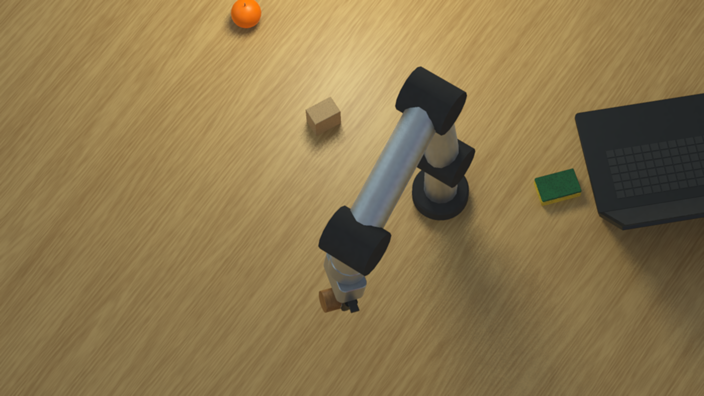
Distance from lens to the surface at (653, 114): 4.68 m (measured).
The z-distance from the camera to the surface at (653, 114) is 4.68 m.
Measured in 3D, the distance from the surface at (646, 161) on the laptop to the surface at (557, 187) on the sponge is 0.25 m.
